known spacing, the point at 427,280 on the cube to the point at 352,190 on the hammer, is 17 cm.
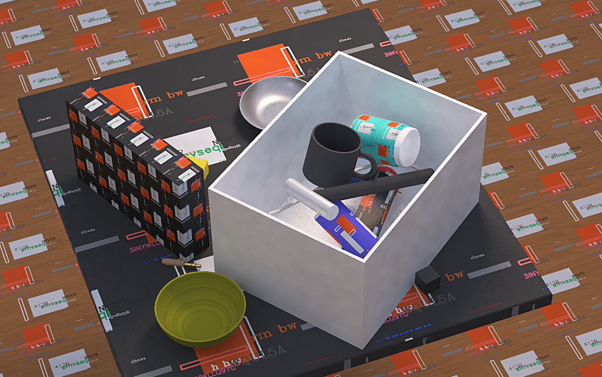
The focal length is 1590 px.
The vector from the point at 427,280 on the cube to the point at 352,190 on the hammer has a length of 17 cm.
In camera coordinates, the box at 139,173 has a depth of 220 cm.
